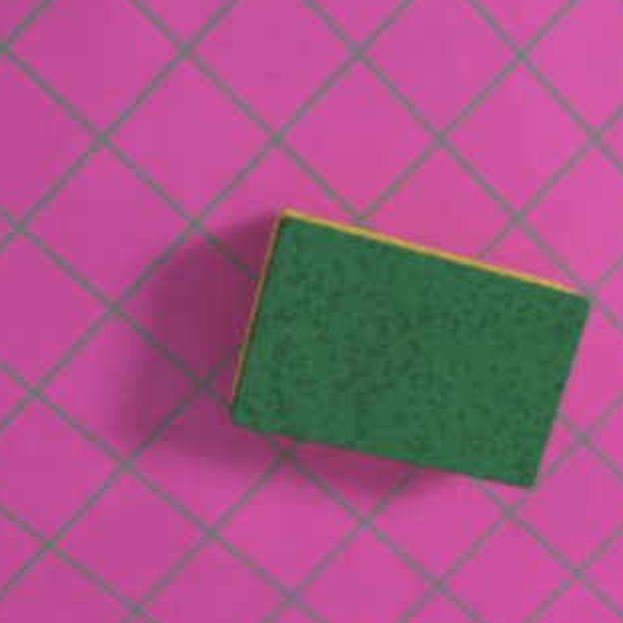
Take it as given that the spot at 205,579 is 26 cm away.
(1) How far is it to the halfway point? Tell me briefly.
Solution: That would be 13 cm.
